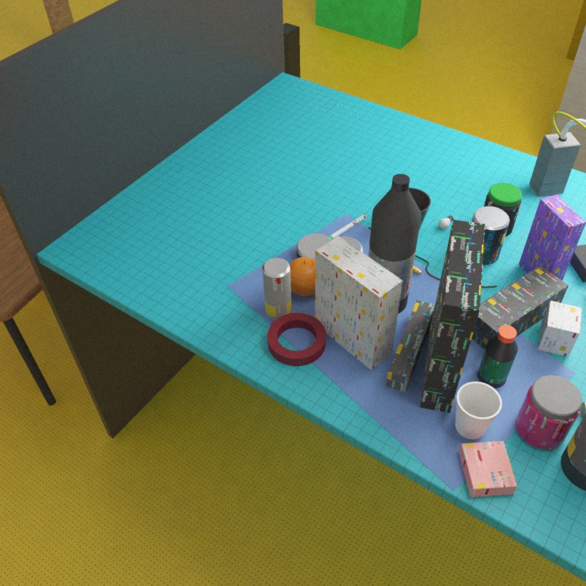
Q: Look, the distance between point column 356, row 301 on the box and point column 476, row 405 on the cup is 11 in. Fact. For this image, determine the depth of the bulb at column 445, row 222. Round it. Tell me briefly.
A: 58 in.
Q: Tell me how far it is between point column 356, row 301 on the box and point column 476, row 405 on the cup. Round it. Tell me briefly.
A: It comes to 11 in.
